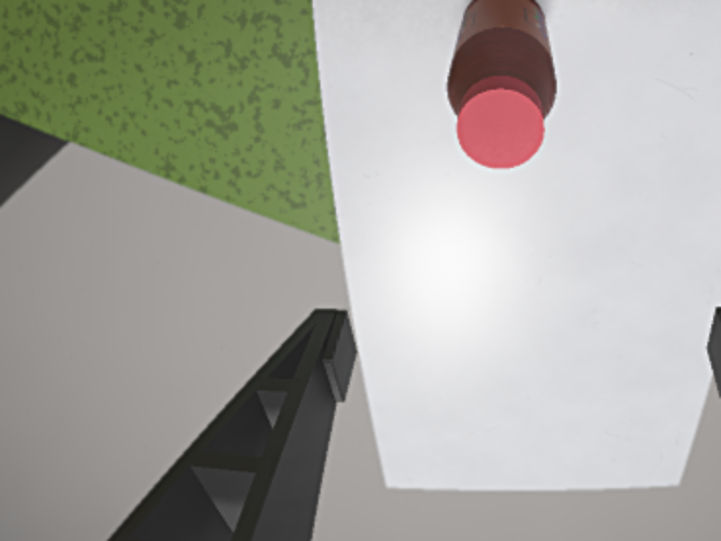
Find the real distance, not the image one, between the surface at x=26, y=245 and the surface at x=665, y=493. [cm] 203.7
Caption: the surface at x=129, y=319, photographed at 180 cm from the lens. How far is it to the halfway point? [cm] 90
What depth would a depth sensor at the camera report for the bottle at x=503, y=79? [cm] 21.6
